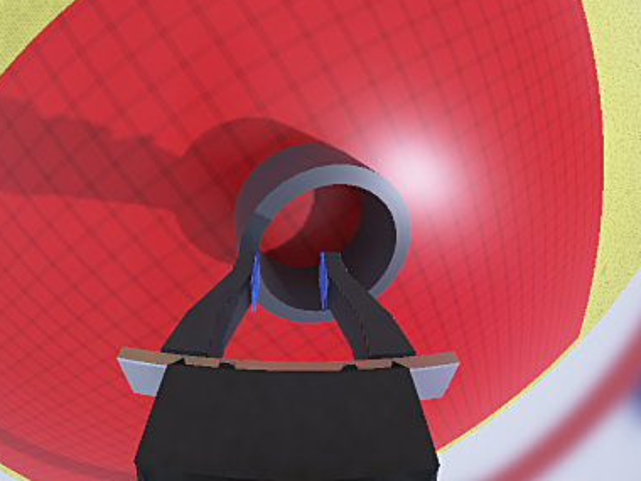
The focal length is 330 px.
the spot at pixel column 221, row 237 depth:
198 mm
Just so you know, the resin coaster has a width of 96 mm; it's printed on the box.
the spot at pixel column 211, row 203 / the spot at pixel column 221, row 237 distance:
24 mm
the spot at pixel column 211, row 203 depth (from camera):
186 mm
